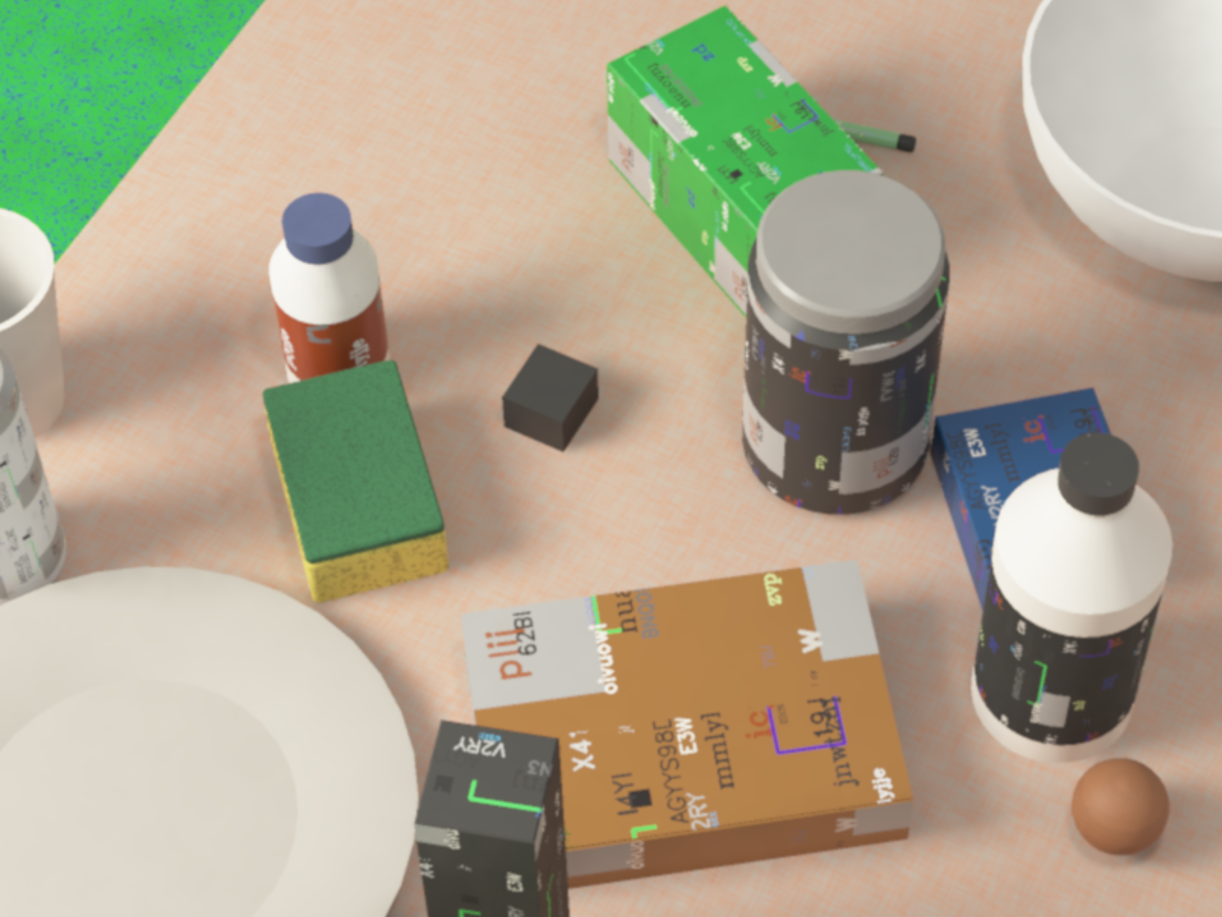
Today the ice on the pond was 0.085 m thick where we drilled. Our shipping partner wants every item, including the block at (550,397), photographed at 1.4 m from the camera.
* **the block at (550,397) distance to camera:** 1.32 m.
